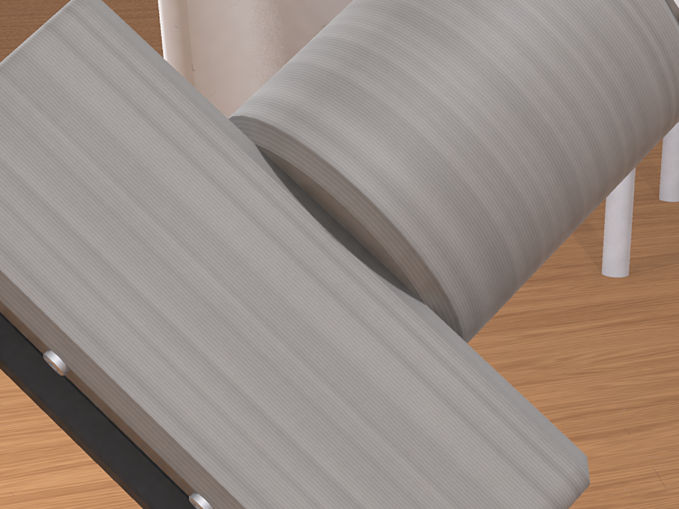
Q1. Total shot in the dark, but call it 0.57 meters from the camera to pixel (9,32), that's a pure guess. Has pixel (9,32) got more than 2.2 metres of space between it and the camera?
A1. Yes.

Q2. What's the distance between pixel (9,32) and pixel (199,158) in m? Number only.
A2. 3.347

